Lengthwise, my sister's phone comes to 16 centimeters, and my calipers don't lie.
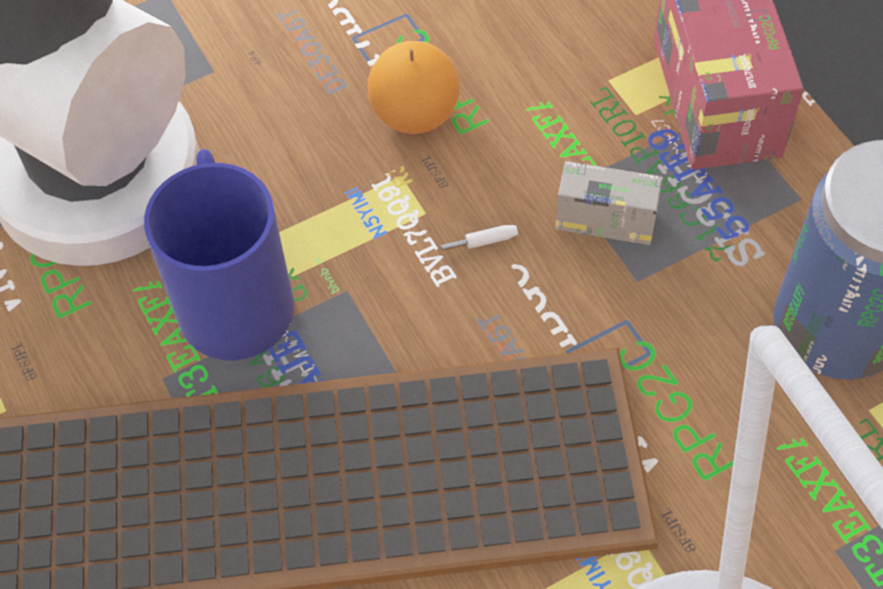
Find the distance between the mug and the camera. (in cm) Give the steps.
Physical size ≈ 12.9 cm
Endpoints: (190, 167), (258, 353)
Apparent size = √((258 - 190)² + (353 - 167)²) = 198 px
Focal length ≈ 1420 px
Distance = focal length · physical size / apparent size = 1420 · 12.9 / 198 = 92.5 cm
